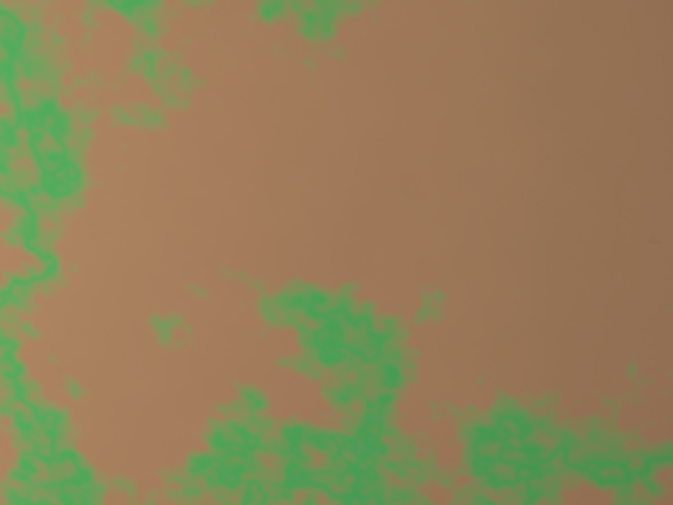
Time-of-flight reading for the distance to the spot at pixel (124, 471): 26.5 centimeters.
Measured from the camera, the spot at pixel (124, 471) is 26.5 centimeters away.
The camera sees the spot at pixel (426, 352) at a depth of 23.3 centimeters.
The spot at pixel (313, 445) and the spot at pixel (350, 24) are 9.6 centimeters apart.
